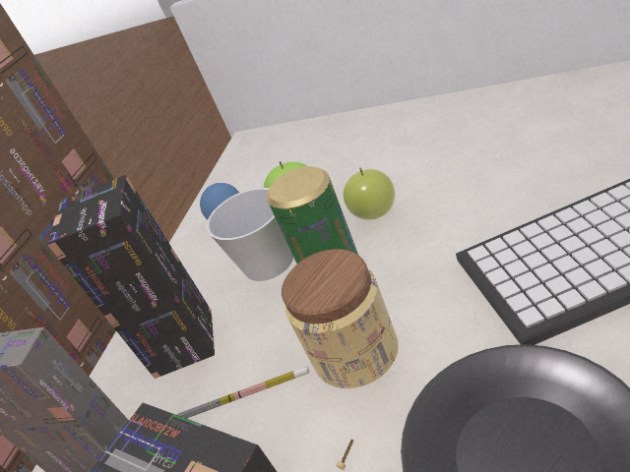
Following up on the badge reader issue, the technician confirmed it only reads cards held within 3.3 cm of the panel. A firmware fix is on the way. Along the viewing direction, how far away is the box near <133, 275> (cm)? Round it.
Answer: 53 cm.
